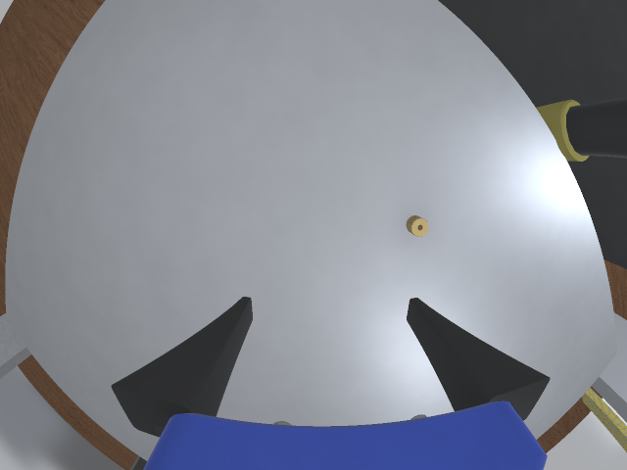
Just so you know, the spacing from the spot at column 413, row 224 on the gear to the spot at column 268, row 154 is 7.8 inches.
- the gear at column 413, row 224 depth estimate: 12 inches
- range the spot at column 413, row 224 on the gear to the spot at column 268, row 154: 7.8 inches
